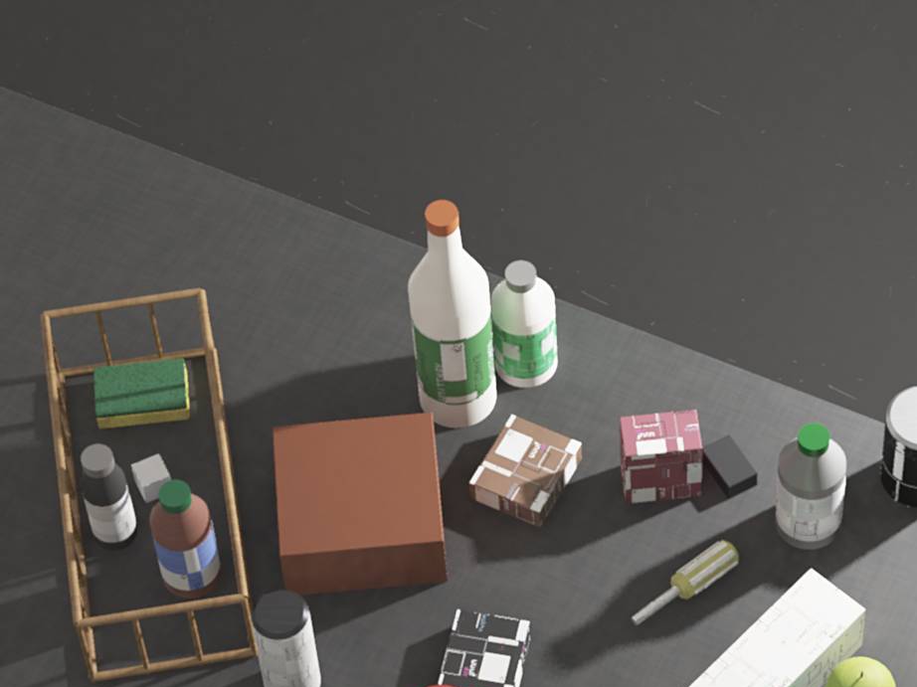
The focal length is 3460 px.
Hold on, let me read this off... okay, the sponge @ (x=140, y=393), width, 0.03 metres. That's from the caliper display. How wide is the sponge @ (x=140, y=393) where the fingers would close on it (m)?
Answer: 0.03
